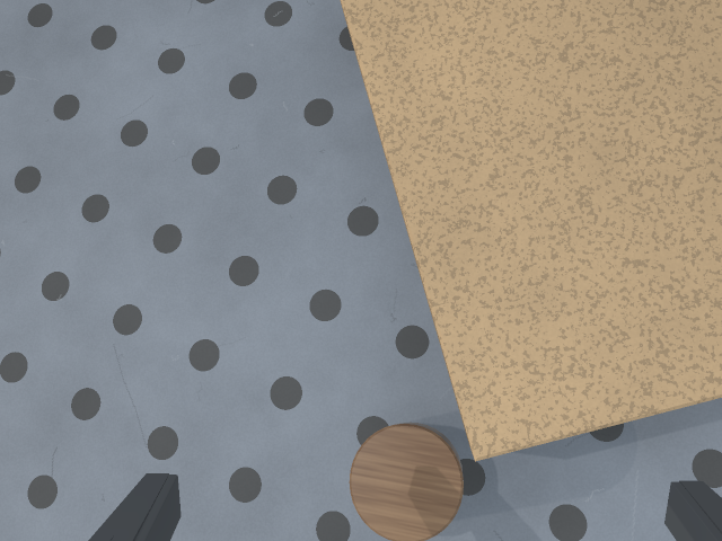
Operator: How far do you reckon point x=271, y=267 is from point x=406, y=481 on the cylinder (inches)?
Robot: 3.8
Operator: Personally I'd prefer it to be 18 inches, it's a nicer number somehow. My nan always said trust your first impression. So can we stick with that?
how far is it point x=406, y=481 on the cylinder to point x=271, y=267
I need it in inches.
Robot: 3.8
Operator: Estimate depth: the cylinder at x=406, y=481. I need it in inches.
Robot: 7.7
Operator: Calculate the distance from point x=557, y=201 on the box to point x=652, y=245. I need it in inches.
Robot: 1
